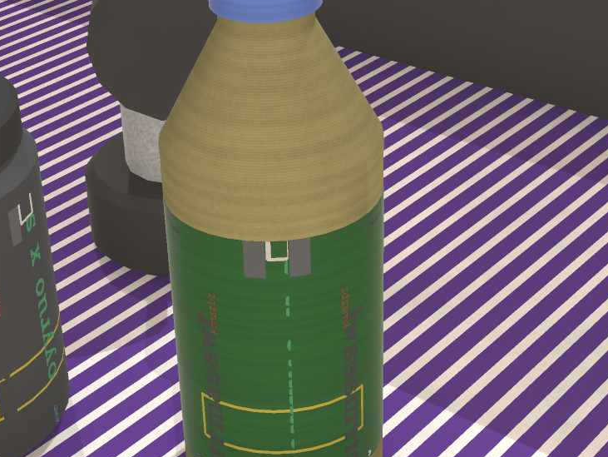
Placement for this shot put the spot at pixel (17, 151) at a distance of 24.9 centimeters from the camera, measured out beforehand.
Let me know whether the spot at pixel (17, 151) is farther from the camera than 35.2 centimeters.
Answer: nope
